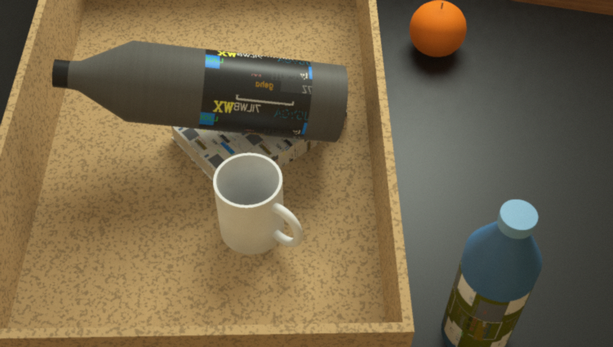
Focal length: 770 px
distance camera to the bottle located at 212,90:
31.6 inches
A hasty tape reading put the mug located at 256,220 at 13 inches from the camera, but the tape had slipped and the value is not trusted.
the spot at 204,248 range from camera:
32.9 inches
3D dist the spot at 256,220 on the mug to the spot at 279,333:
6.5 inches
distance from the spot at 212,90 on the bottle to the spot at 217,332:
10.8 inches
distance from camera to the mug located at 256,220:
30.7 inches
